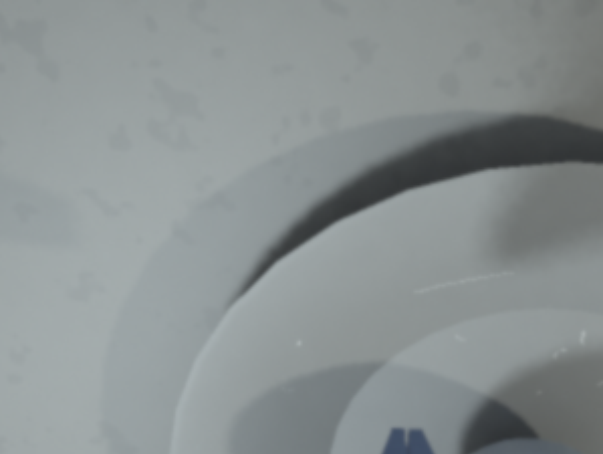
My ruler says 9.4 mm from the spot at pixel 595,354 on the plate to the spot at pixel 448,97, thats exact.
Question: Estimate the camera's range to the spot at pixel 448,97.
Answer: 19.7 centimeters.

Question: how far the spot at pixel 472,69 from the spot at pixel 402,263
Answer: 5.6 centimeters.

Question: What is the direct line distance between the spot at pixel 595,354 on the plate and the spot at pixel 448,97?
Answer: About 9.4 centimeters, going by the photo. Is 9.4 mm a typo?

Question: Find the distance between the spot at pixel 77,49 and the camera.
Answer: 20.6 centimeters.

